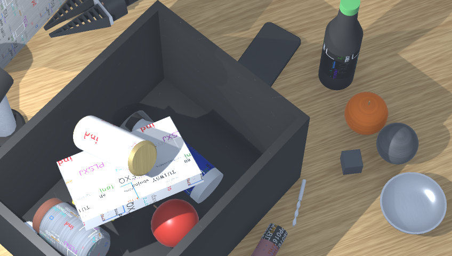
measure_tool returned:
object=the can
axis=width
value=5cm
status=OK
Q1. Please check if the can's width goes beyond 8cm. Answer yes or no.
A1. no

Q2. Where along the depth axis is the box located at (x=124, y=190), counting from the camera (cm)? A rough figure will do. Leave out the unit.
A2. 157

